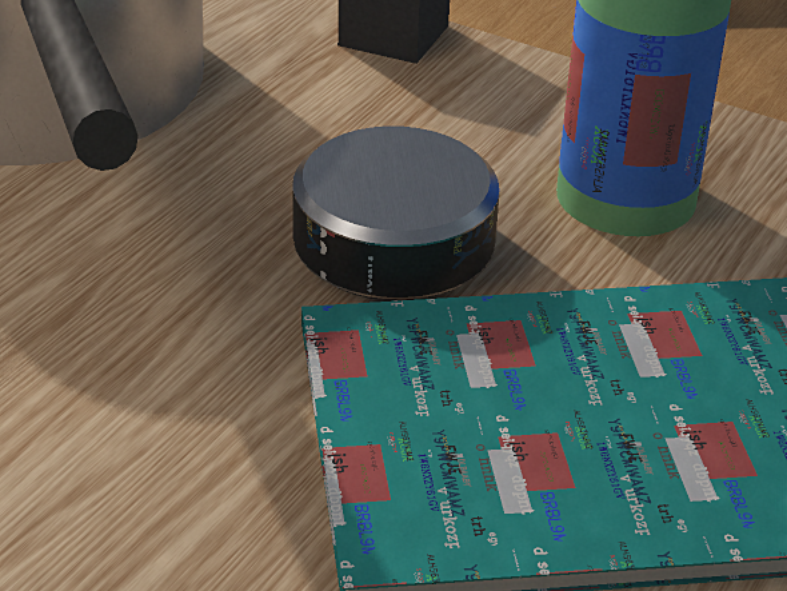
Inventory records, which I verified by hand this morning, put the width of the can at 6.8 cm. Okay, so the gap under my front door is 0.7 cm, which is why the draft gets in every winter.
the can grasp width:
6.8 cm
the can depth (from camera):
51.5 cm
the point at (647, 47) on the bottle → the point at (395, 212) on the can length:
9.8 cm
